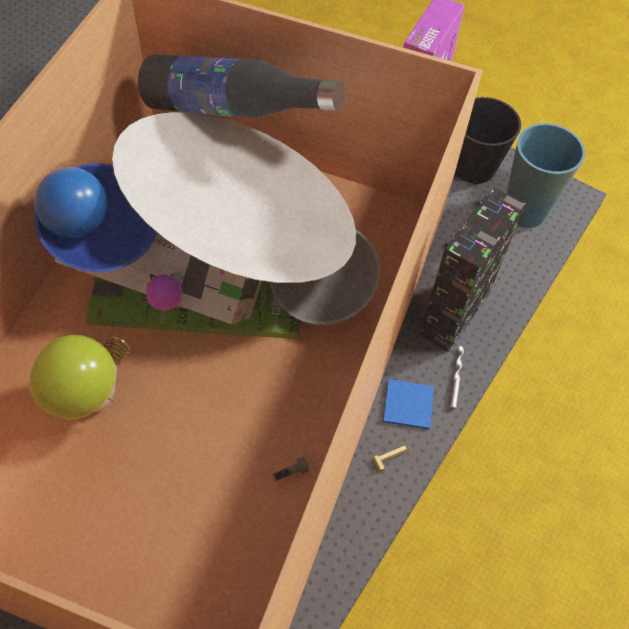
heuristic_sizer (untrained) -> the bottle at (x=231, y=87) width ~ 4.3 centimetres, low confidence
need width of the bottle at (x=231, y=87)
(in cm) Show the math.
Distance from the camera ≈ 83.9 cm
Edges: (238, 116), (244, 59)
Span in pixels = √((244 − 238)² + (116 − 59)²) = 57 px
Focal length ≈ 800 px
True span = distance from the camera × span in pixels ÷ focal length = 83.9 × 57 ÷ 800 = 6.0 cm
